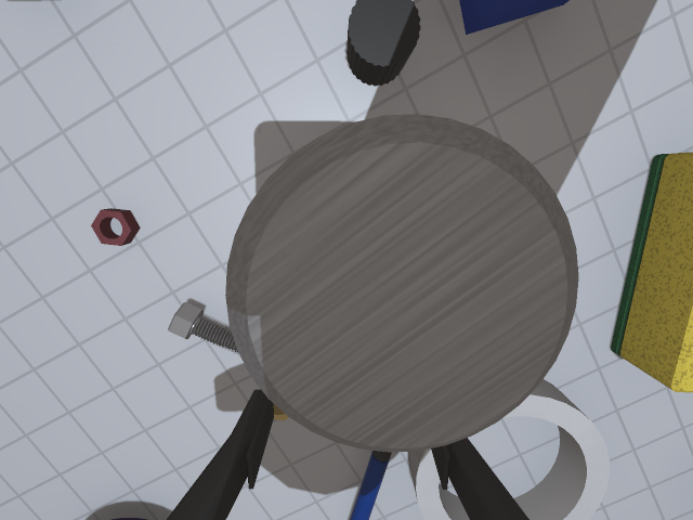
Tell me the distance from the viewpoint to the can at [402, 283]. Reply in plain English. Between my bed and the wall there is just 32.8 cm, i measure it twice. That's 5.1 cm.
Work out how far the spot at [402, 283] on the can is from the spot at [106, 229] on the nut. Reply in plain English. That's roughly 17.8 cm.
